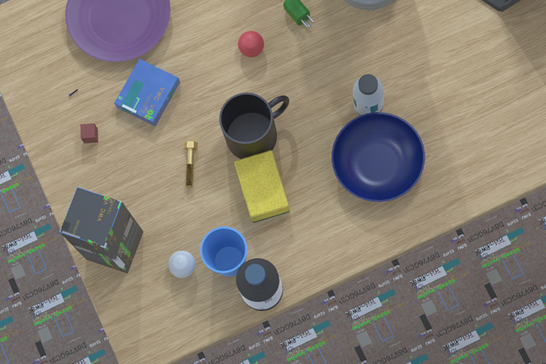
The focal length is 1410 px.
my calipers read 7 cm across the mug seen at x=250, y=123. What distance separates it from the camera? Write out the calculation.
Real size = 7.0 cm (given)
Edges: (219, 124), (275, 128)
Size in the image = sqrt((275 - 219)^2 + (128 - 124)^2) = 56 px
Depth = focal length * real size / size in the image = 1410 * 7.0 / 56 = 176.2 cm
